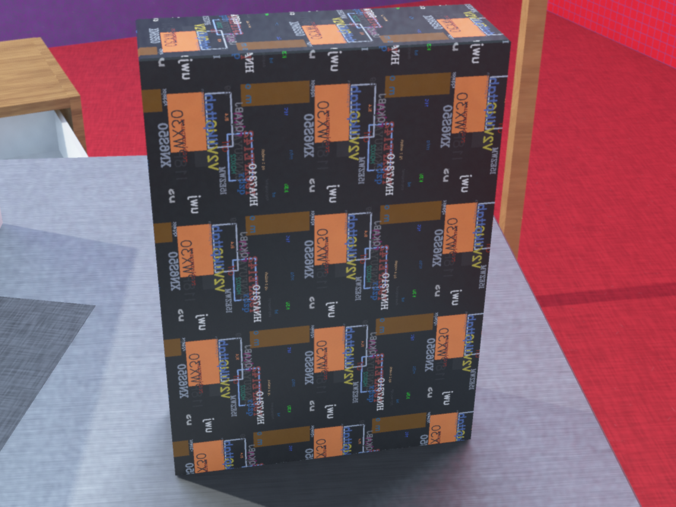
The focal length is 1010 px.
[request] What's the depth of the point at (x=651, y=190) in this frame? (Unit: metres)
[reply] roughly 2.518 m
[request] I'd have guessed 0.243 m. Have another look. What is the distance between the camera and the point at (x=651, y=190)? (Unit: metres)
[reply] roughly 2.518 m
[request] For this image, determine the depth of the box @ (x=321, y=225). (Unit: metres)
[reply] roughly 0.45 m
